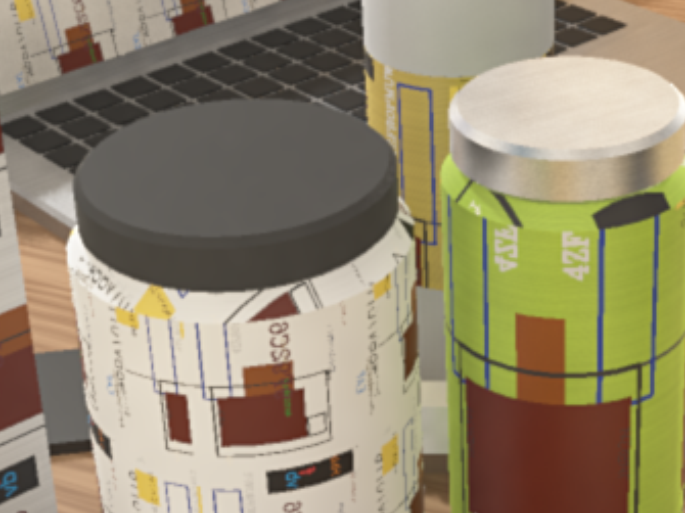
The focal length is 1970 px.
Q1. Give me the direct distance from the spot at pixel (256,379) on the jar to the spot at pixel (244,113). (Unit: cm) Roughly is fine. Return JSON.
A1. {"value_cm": 8}

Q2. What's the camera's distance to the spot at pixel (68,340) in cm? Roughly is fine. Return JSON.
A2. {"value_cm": 69}

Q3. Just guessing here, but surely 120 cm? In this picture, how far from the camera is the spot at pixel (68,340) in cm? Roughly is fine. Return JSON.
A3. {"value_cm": 69}

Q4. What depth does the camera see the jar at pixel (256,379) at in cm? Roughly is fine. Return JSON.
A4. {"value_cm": 46}

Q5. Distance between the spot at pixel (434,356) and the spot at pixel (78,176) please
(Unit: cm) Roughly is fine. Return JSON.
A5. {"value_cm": 19}

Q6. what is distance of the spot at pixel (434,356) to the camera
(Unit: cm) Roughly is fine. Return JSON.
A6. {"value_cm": 65}

